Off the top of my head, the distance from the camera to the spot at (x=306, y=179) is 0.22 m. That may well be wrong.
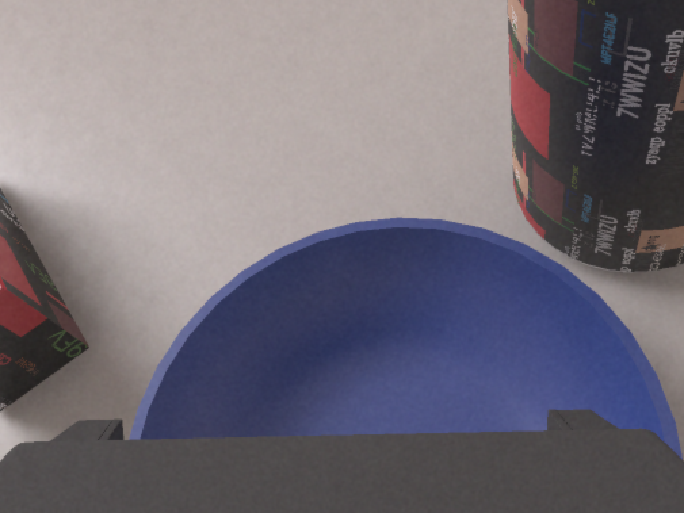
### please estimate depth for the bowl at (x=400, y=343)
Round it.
0.21 m.

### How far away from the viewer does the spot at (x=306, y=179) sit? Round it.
0.25 m.

